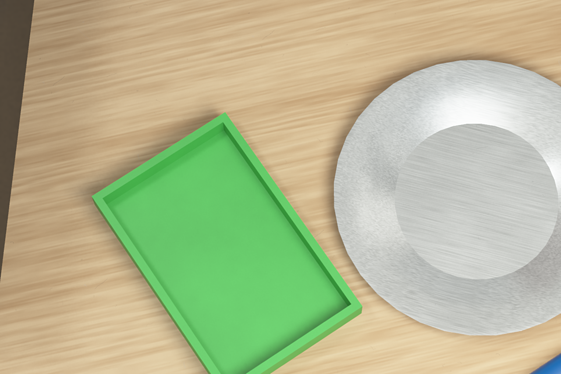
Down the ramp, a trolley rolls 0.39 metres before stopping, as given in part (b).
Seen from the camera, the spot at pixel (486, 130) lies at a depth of 1.35 metres.
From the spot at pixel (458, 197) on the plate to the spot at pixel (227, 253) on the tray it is 0.17 metres.
